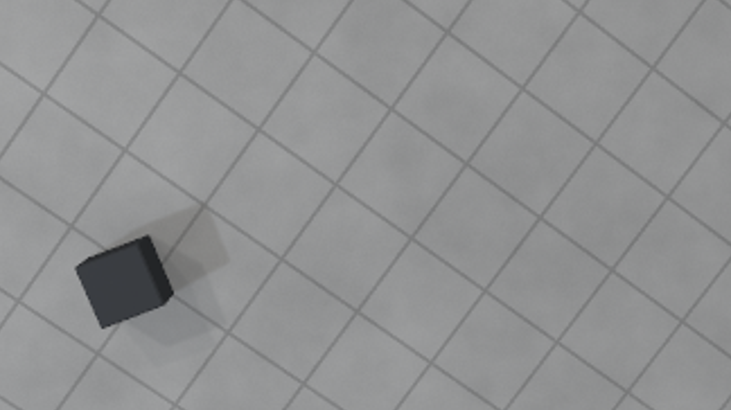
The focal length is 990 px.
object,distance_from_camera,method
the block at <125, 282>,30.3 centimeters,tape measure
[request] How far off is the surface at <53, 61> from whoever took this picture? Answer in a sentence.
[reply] The depth is 31 centimeters.
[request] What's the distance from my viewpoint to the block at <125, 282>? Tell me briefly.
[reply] Using the given value, 30.3 centimeters.
